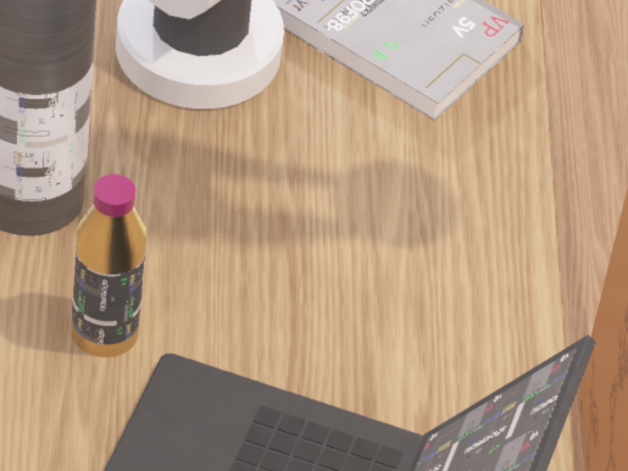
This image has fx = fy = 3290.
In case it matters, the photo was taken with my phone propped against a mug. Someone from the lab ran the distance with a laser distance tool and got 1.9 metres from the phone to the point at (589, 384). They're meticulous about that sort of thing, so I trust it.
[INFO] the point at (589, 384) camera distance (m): 1.9
